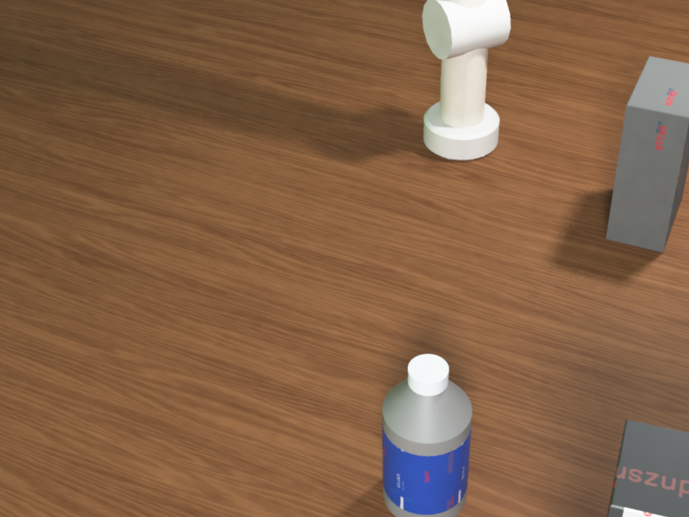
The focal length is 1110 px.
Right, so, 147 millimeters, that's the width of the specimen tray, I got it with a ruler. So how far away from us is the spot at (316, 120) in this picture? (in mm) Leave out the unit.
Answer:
1339
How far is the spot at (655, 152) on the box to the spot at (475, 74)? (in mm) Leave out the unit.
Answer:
238
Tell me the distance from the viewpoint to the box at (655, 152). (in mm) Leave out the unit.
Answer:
1063
